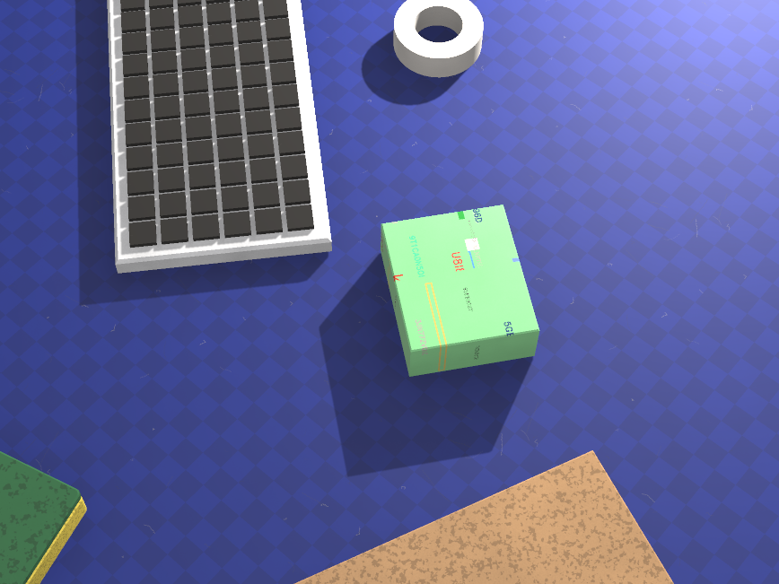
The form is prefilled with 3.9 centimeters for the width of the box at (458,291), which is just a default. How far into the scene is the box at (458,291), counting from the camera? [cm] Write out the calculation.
Actual size: about 7.6 cm
Endpoints: (392, 300), (523, 278)
Size in the image = sqrt((523 - 392)^2 + (300 - 278)^2) = 133 px
Focal length: about 1410 px
Distance = focal length * actual size / size in the image = 1410 * 7.6 / 133 = 80.6 cm
